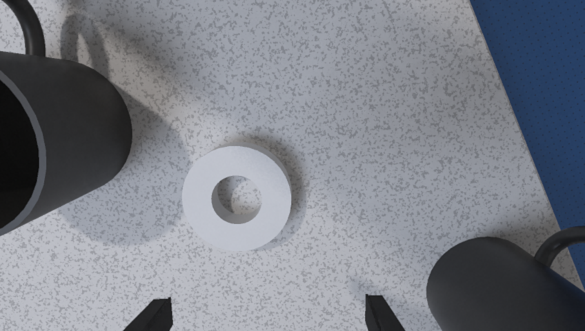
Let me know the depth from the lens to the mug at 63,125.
Approx. 174 mm
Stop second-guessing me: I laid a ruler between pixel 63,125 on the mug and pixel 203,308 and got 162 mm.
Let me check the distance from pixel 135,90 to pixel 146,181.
Approx. 60 mm
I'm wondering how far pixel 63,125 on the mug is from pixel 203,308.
162 mm
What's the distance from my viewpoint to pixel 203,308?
Approx. 271 mm
